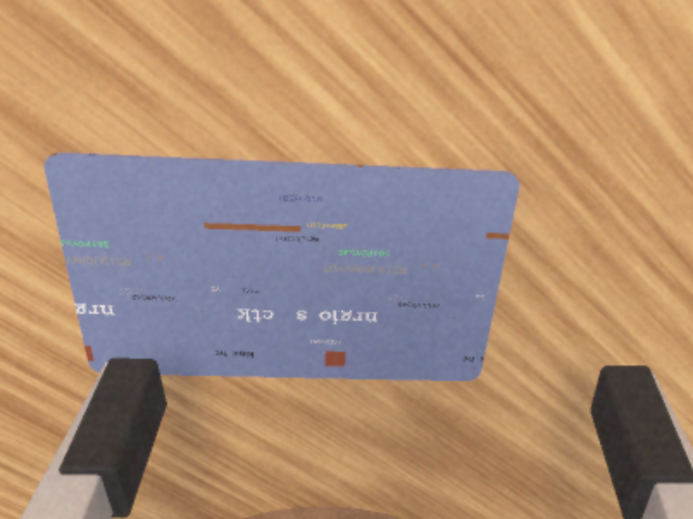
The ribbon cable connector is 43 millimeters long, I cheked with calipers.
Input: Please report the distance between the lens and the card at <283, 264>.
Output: 140 millimeters, roughly.
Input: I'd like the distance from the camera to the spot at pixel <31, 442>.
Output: I'd say 172 millimeters.
